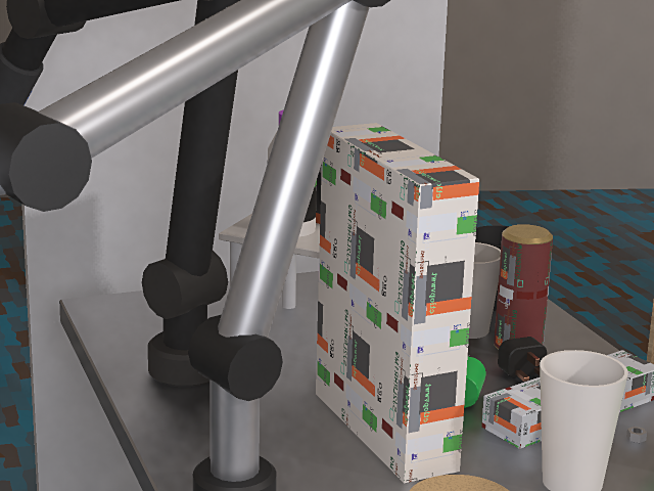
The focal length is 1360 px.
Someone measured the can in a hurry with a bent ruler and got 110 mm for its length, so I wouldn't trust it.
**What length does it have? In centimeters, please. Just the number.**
11.8

